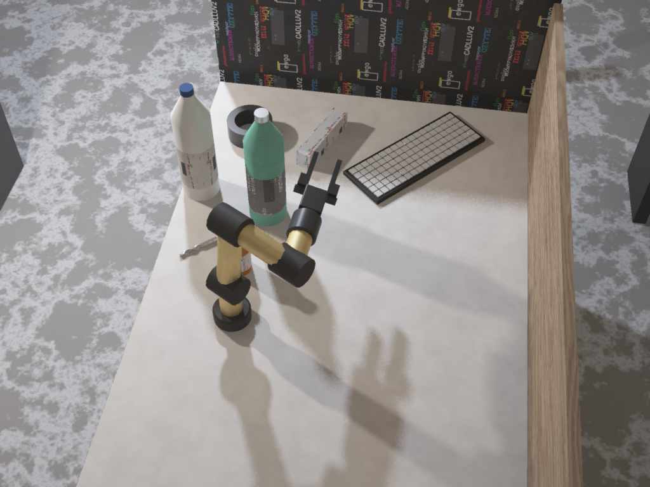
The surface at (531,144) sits 6.9ft from the camera.
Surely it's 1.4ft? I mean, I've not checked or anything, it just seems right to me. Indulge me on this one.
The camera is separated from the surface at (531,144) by 6.9ft.
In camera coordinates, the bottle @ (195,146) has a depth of 6.3ft.
